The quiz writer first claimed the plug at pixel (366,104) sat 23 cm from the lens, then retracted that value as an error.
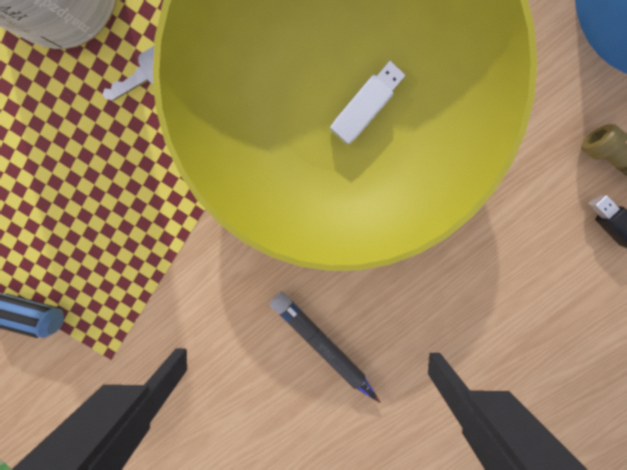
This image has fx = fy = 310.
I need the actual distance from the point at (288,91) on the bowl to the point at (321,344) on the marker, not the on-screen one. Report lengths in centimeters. ~15.7 cm
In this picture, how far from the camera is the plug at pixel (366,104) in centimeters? The depth is 17.4 cm.
